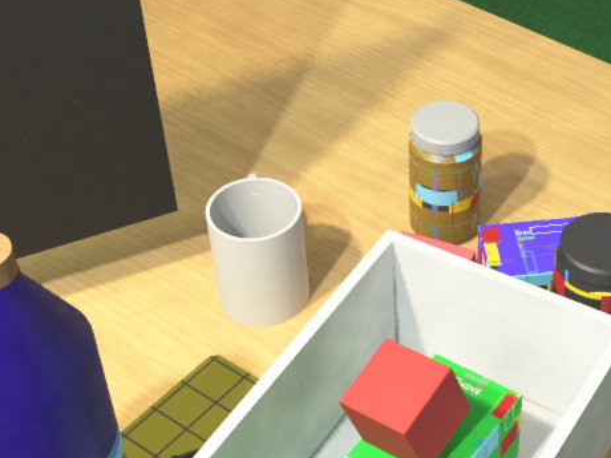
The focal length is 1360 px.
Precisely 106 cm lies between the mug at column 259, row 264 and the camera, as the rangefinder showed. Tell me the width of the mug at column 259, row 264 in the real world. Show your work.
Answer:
Distance: about 106.0 cm (as stated)
Opposite edges: (213, 255), (304, 244)
Size in pixels = sqrt((304 - 213)^2 + (255 - 244)^2) = 92 px
Actual size = distance * size in pixels / focal length = 106.0 * 92 / 1360 = 7.2 cm
